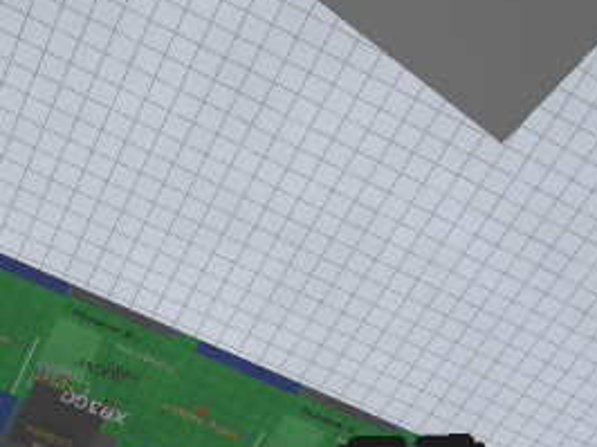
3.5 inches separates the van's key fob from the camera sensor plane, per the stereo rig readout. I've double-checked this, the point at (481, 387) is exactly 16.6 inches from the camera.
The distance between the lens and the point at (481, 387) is 16.6 inches.
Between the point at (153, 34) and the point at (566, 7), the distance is 5.9 inches.
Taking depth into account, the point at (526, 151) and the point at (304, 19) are 3.8 inches apart.
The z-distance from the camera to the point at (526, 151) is 14.4 inches.
